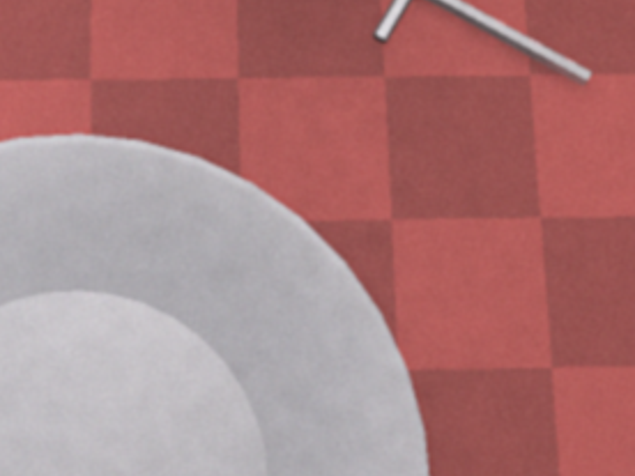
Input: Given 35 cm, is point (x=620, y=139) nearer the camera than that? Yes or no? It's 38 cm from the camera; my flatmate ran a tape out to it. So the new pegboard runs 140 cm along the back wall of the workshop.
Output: no
